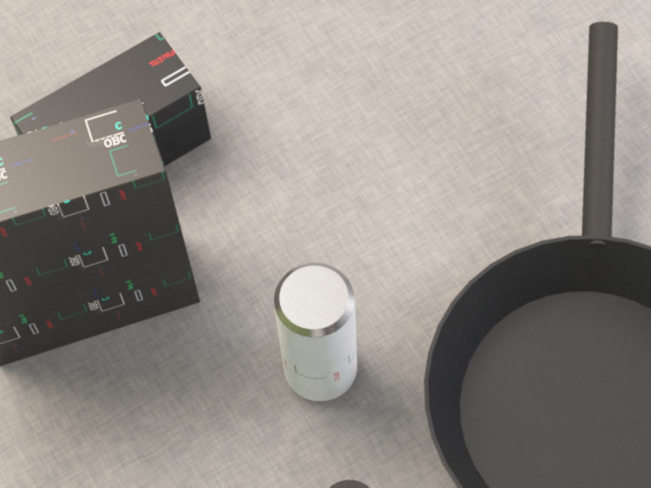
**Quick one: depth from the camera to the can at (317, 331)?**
40.6 inches.

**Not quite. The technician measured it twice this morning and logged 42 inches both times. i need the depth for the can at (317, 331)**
42 inches.

